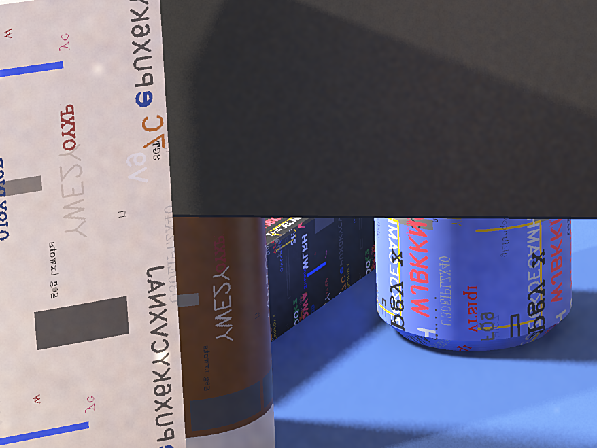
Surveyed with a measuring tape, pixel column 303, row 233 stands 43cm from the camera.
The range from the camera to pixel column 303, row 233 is 43cm.
